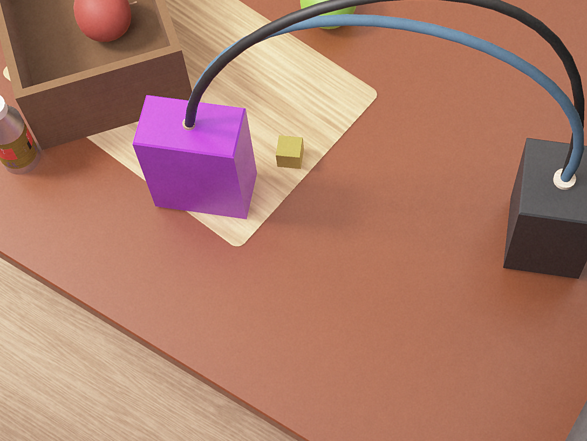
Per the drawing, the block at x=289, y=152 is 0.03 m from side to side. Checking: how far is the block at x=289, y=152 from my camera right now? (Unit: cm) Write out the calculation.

Physical size = 3.0 cm (given)
Opposite edges: (276, 150), (303, 153)
Apparent size = √((303 − 276)² + (153 − 150)²) = 27 px
Focal length ≈ 1100 px
Distance = focal length × physical size / apparent size = 1100 × 3.0 / 27 = 122.2 cm
